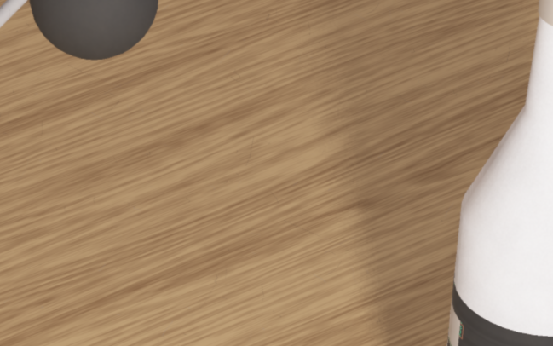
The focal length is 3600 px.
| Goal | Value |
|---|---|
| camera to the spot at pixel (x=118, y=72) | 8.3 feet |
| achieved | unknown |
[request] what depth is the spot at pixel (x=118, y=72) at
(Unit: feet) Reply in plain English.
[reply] Looks like 6.4 feet.
